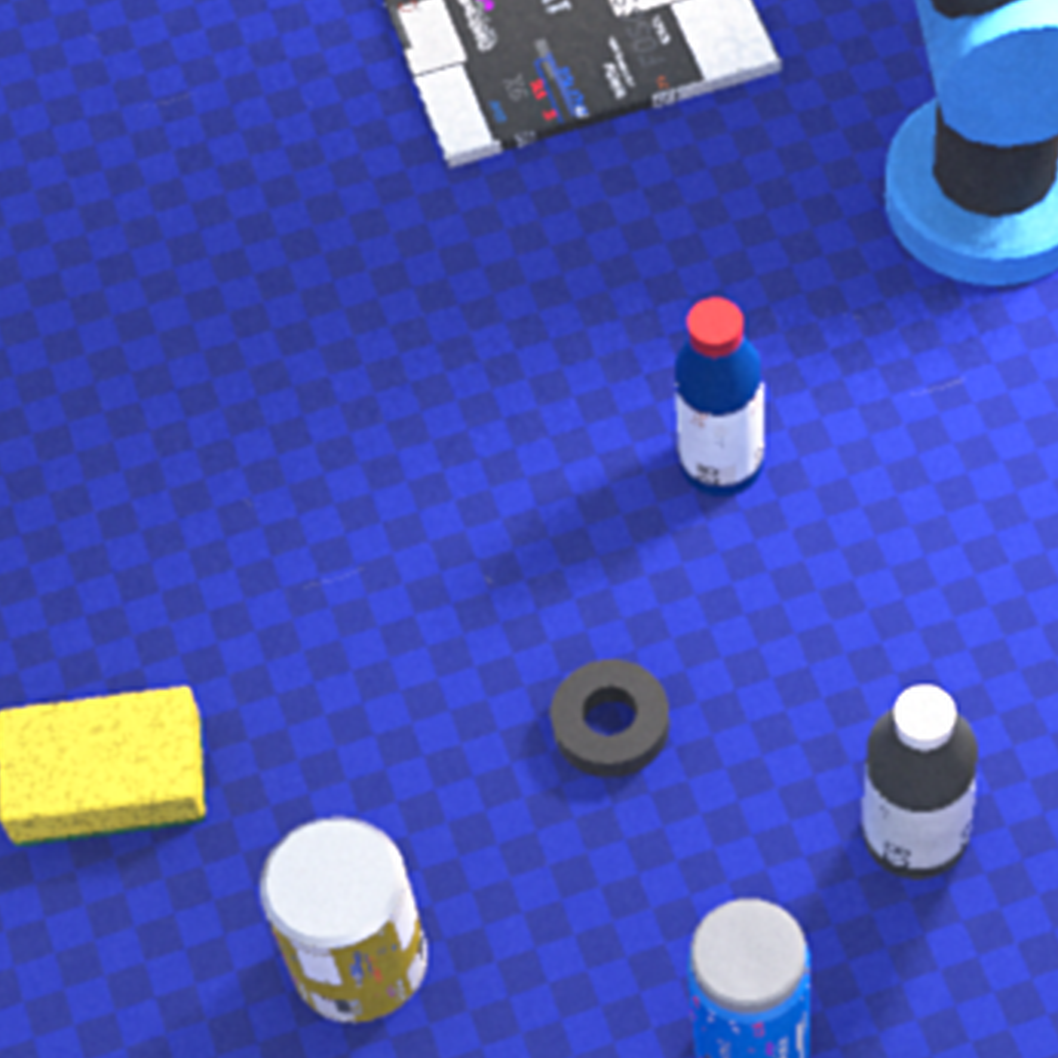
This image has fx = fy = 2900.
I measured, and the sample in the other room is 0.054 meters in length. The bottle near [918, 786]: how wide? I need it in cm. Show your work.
Distance ≈ 153.1 cm
Edge pixels: (864, 781), (972, 785)
Span in the image = √((972 - 864)² + (785 - 781)²) = 108 px
Actual span = distance × span in the image / focal length = 153.1 × 108 / 2900 = 5.7 cm
